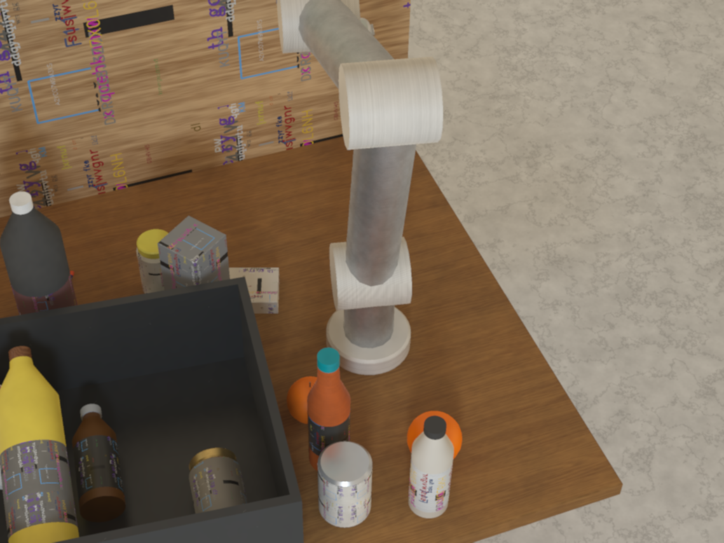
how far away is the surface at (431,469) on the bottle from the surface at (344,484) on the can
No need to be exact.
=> 0.1 metres.
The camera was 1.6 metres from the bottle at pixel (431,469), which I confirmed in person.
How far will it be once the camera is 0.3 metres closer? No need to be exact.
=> 1.3 metres.
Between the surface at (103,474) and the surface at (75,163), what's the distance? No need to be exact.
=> 0.6 metres.
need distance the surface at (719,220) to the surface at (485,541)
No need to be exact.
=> 1.2 metres.
